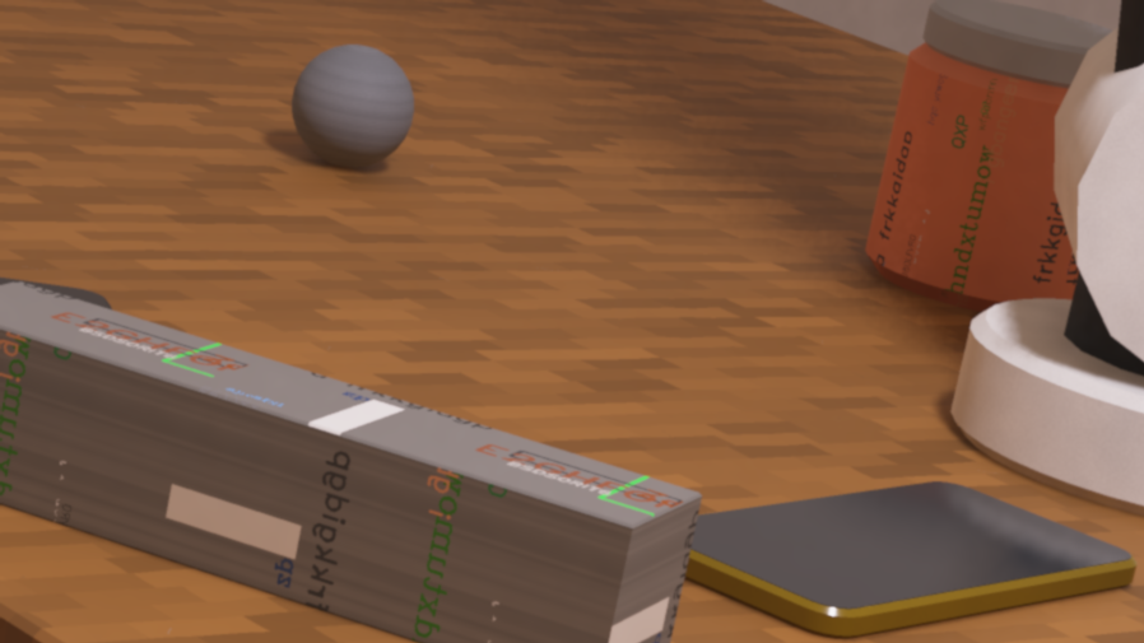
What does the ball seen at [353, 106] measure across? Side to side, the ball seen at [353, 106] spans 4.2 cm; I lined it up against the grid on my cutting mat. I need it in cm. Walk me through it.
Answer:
Physical span = 4.2 cm (as stated)
No estimate is needed, so the answer is 4.2 cm.
